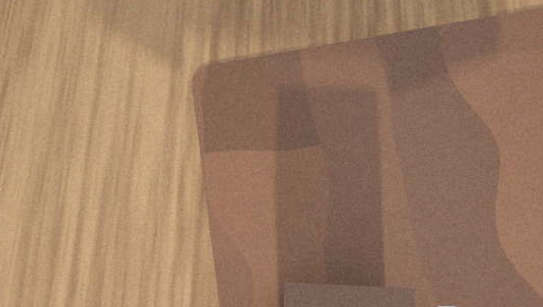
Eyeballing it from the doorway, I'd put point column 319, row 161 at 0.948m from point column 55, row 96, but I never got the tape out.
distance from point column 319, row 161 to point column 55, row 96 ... 0.116m
